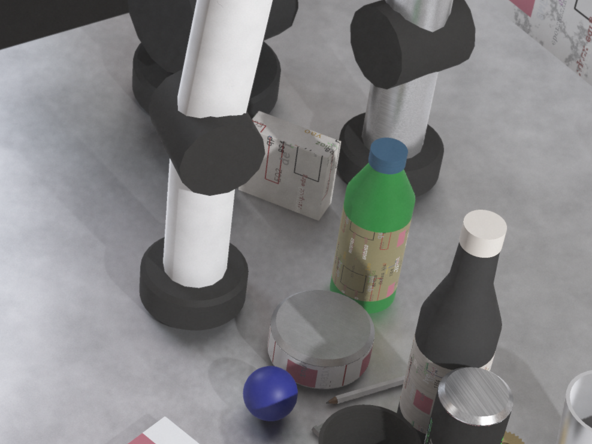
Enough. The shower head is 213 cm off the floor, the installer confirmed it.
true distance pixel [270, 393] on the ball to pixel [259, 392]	0.8 cm
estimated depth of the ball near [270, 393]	115 cm
